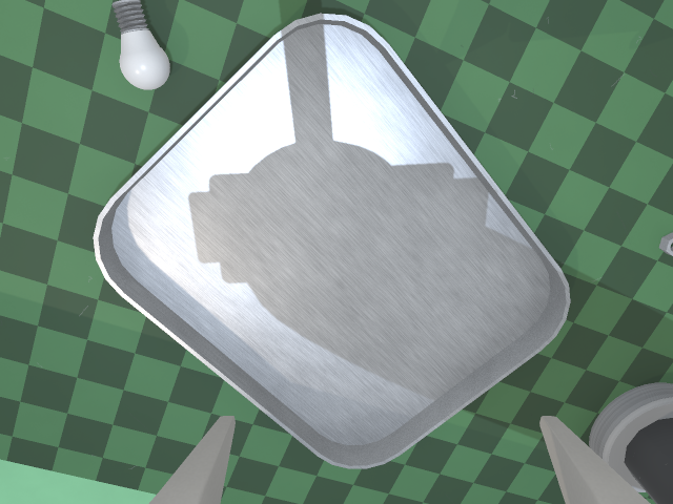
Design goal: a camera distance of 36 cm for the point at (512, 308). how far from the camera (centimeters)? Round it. approx. 32 cm
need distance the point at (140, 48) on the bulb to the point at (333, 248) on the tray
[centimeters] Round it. approx. 15 cm
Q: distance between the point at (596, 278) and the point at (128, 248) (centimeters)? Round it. approx. 30 cm
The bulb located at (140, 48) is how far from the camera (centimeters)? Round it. approx. 23 cm
